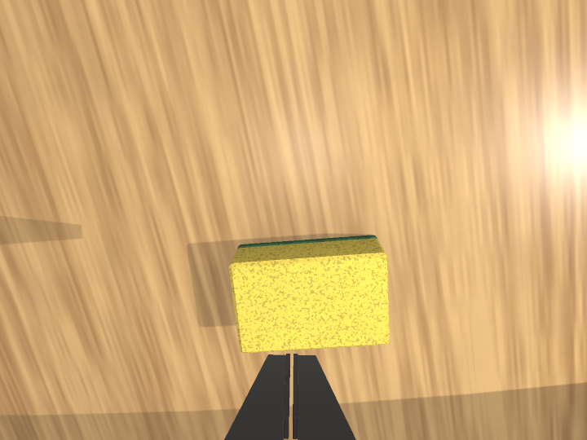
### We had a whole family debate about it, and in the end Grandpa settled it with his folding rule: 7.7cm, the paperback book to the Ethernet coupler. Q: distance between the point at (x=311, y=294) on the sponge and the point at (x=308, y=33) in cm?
14.7

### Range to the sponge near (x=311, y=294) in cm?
23.8

